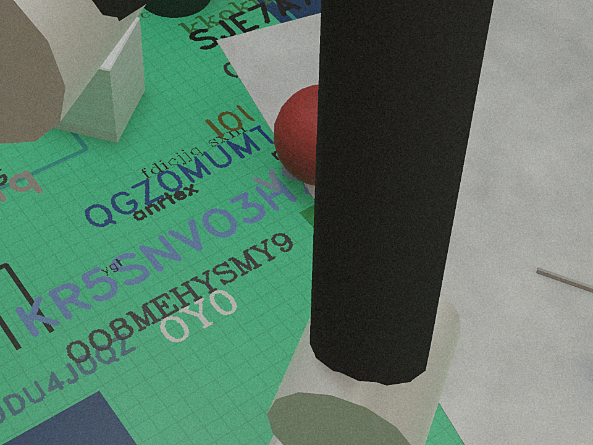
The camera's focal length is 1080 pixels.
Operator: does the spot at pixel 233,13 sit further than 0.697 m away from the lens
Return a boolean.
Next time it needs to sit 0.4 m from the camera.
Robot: true
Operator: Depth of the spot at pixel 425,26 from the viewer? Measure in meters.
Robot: about 0.31 m
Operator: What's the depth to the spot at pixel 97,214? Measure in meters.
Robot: about 0.717 m
